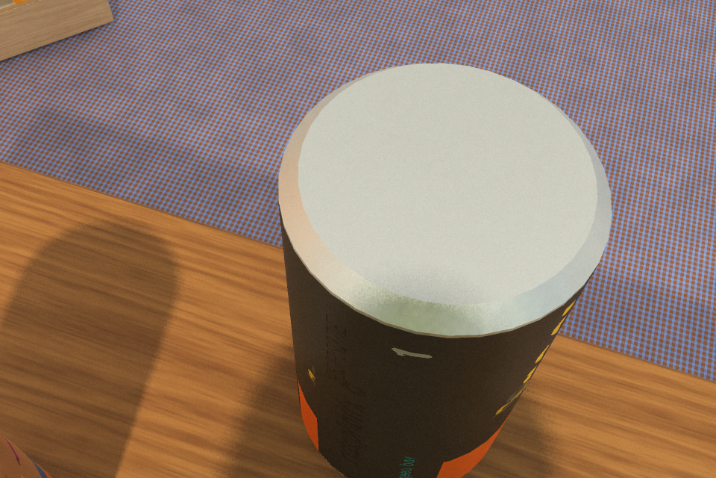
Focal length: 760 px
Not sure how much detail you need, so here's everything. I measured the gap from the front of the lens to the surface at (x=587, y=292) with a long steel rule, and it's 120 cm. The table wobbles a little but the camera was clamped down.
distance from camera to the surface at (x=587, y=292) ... 120 cm
